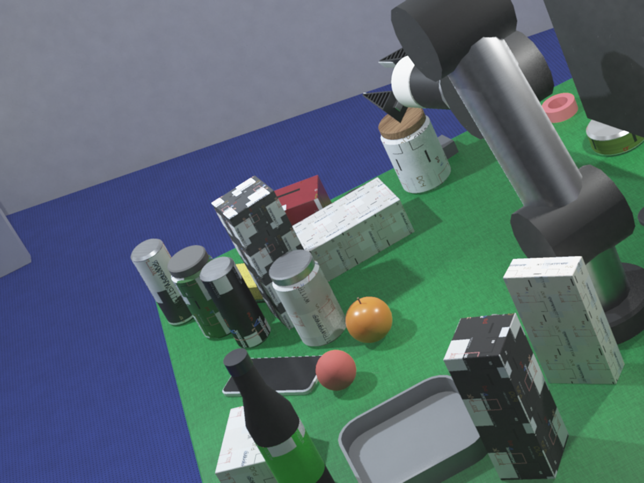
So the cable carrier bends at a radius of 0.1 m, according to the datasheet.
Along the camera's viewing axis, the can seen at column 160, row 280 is 2.22 m out.
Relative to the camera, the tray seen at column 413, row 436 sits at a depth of 1.83 m.
